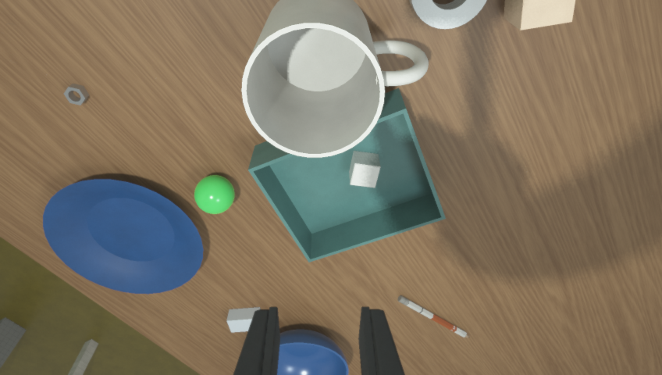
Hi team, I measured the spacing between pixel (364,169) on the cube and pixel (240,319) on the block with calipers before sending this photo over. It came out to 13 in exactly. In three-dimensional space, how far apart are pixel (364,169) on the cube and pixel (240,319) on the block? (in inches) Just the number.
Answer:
13
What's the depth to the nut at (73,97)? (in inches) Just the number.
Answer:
17.9
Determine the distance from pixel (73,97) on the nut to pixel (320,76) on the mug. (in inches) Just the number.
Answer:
10.5
